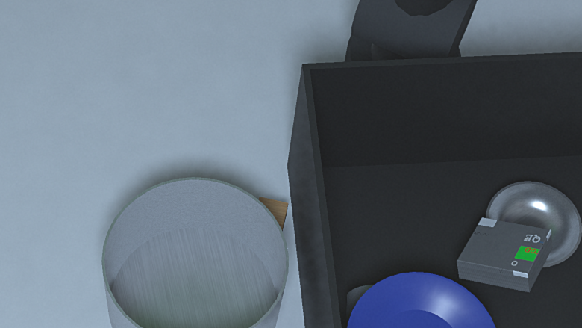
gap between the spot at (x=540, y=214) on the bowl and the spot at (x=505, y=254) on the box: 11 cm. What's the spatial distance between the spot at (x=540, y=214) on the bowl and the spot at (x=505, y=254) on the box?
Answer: 11 cm
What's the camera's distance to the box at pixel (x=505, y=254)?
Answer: 131 cm
